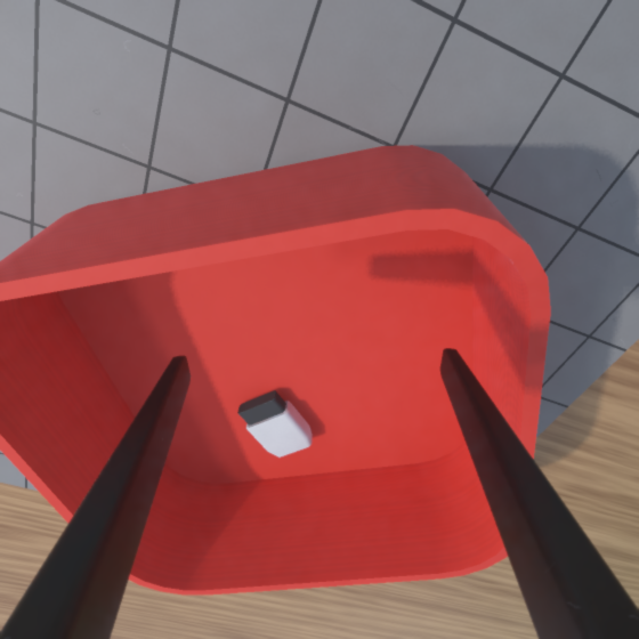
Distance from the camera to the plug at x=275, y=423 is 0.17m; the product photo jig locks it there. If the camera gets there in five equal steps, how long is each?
That would be 0.034m.
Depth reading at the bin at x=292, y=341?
It's 0.157m away.
